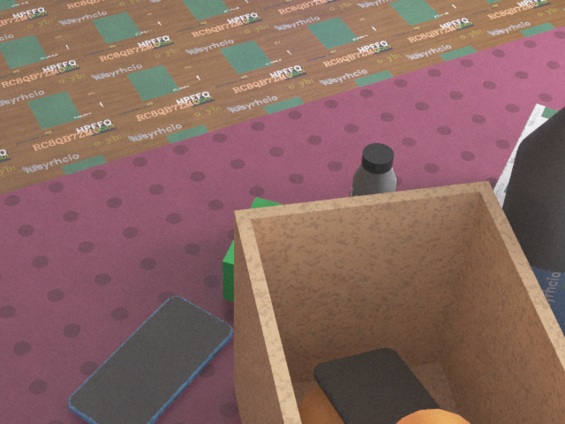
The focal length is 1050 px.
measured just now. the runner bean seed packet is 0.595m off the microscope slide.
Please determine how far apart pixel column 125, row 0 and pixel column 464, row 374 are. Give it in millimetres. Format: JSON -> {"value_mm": 1802}
